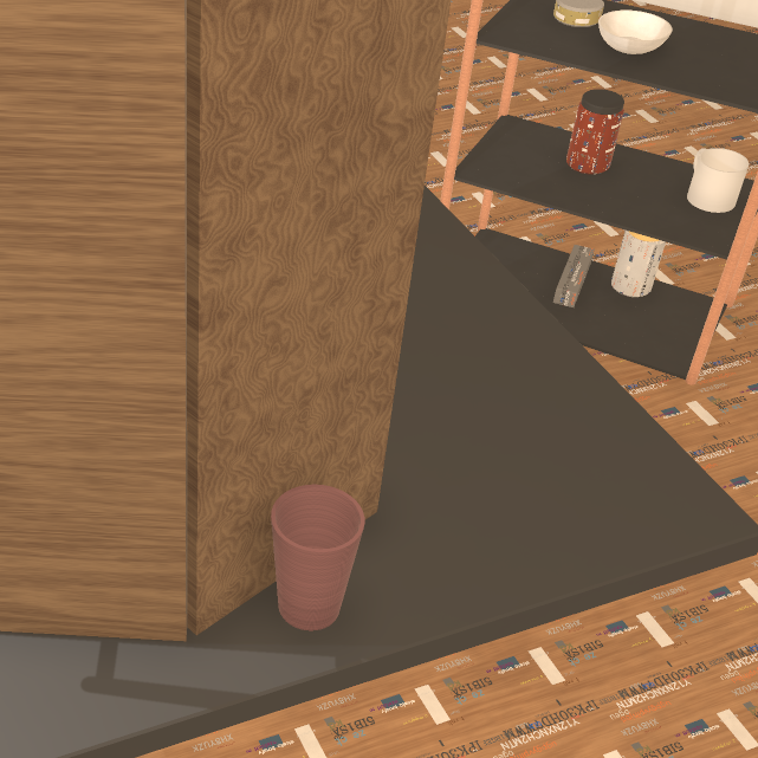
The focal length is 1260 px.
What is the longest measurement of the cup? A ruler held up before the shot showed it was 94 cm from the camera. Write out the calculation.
Depth ≈ 94.0 cm (your figure)
Edges: (317, 485), (317, 629)
Size in pixels = 629 - 485 = 144 px
Actual size = depth × size in pixels / focal length = 94.0 × 144 / 1260 = 10.7 cm
